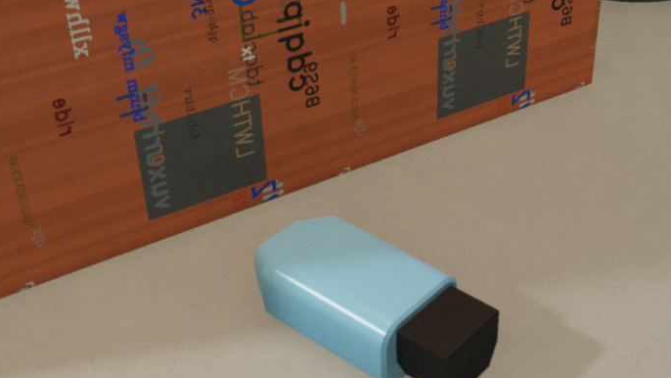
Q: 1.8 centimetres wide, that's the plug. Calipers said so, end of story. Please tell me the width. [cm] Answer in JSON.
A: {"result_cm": 1.8}
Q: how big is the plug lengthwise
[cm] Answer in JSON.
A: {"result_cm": 3.9}
